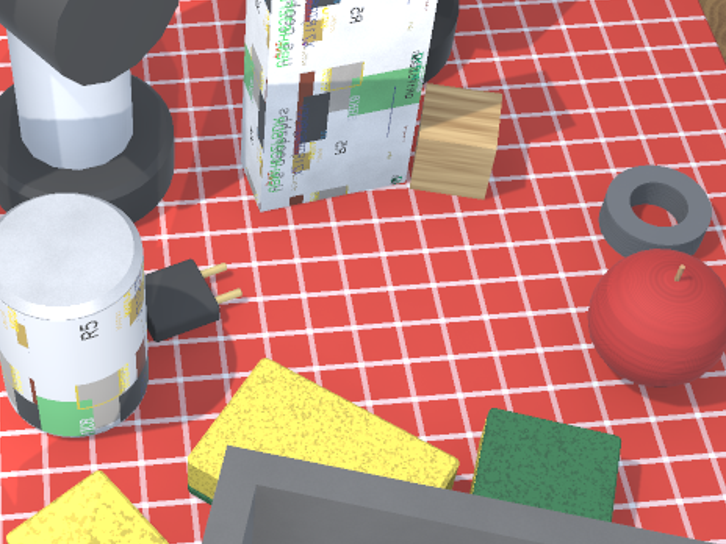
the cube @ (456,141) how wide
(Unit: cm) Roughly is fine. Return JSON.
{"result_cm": 4}

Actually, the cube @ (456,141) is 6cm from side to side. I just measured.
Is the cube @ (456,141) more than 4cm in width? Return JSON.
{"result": true}

